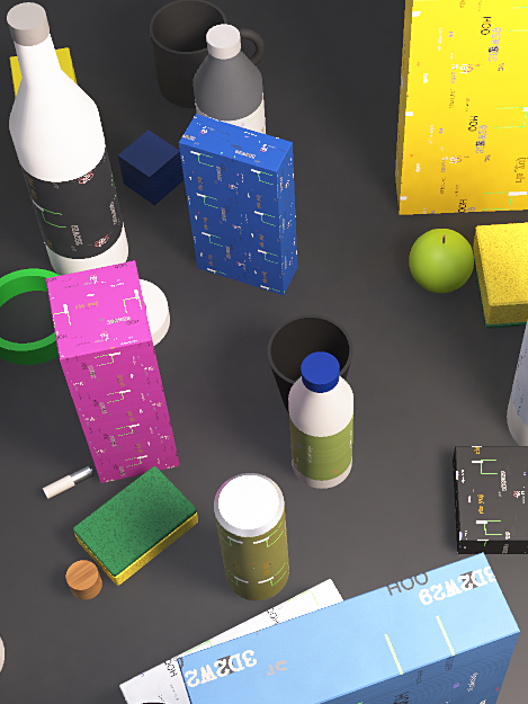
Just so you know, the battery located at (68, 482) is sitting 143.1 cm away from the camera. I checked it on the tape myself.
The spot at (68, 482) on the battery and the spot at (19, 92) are 41.7 cm apart.
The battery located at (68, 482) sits 143.1 cm from the camera.
